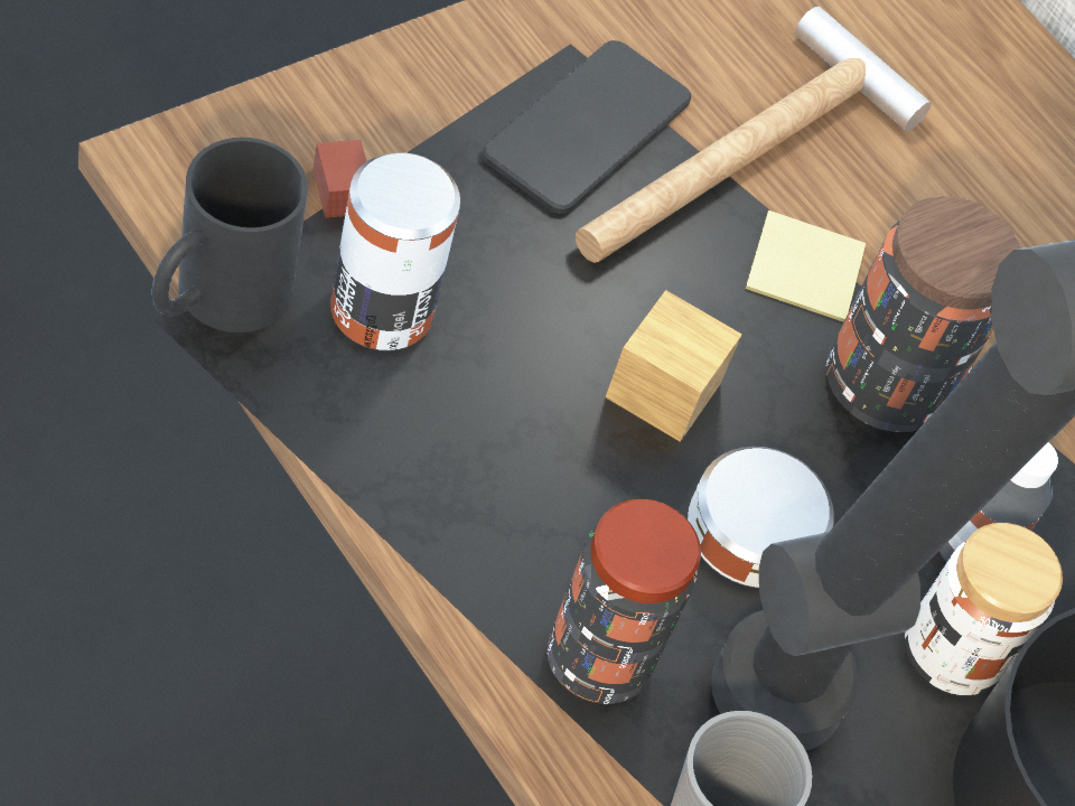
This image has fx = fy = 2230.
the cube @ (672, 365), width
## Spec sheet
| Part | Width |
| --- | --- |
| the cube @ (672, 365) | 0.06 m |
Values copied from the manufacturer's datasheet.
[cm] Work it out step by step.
True span: about 6.0 cm (your figure)
No estimate is needed, so the answer is 6.0 cm.
